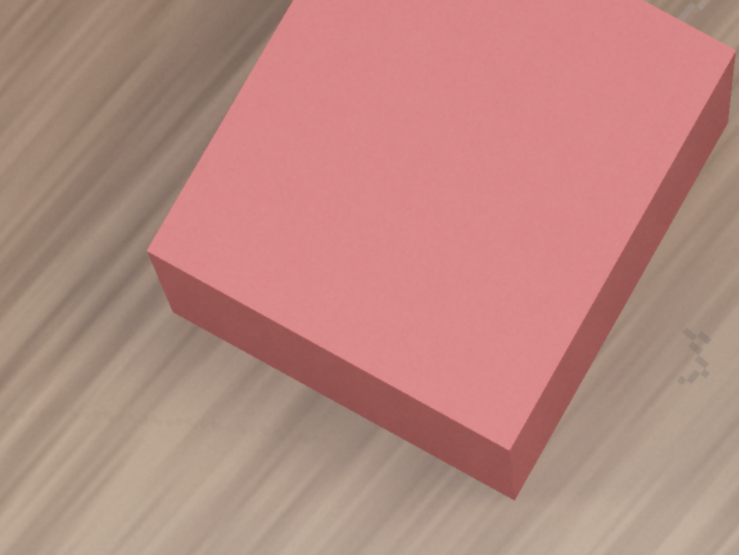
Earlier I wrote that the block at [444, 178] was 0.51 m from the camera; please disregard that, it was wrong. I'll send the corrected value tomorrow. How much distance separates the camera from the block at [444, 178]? 0.501 m
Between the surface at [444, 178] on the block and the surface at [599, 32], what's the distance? 0.021 m
